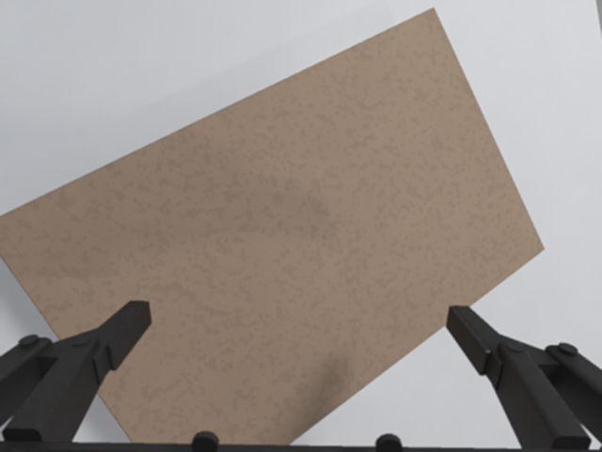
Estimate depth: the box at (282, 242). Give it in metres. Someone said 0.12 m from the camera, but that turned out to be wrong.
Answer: 0.16
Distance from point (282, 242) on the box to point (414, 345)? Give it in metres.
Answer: 0.09
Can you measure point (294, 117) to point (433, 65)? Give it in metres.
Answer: 0.09
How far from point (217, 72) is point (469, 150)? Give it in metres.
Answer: 0.15
